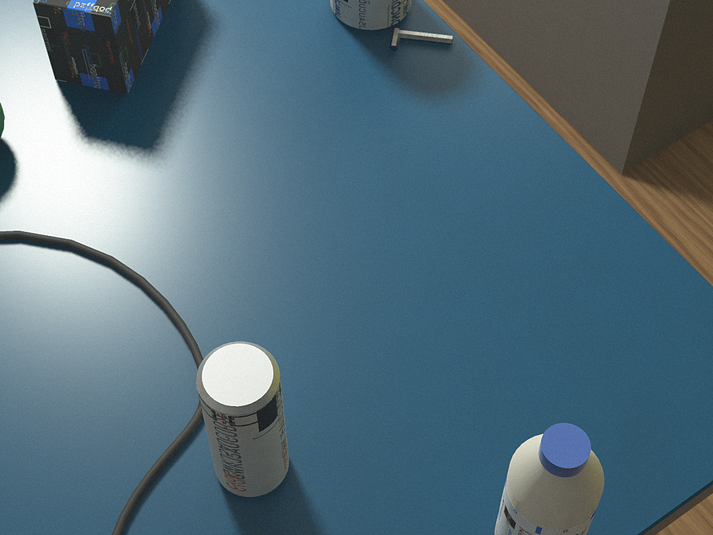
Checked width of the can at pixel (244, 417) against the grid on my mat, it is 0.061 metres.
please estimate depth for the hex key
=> 1.37 metres.
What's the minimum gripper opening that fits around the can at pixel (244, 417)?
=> 0.061 metres.
